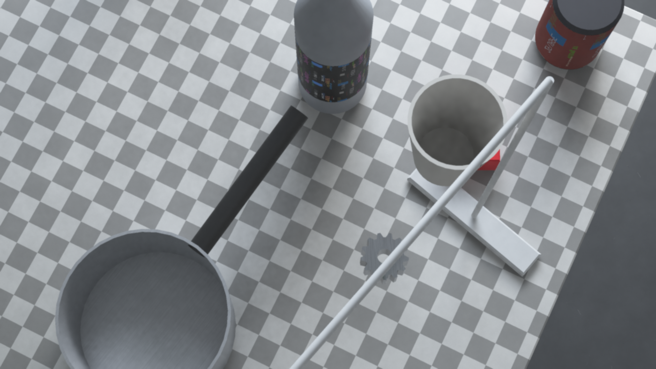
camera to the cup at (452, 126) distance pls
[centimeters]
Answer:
Roughly 92.2 centimeters from the viewpoint.
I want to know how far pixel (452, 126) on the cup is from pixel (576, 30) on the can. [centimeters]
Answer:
approx 31.2 centimeters
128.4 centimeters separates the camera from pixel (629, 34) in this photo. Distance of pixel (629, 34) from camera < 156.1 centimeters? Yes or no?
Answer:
yes
